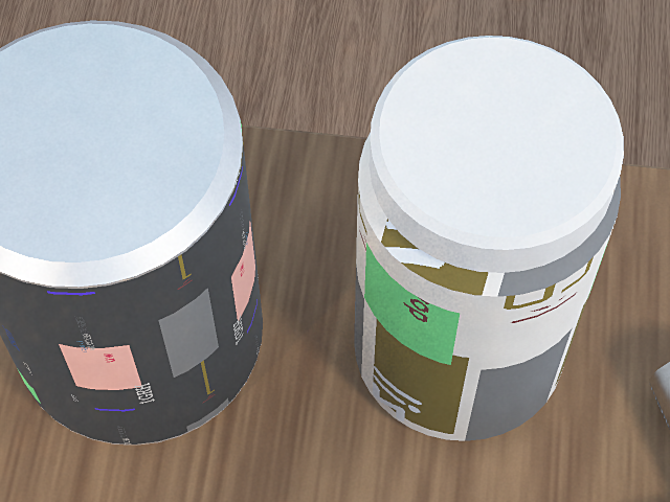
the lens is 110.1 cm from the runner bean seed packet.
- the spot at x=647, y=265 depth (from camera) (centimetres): 43.8
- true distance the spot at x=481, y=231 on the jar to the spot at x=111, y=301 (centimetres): 8.6
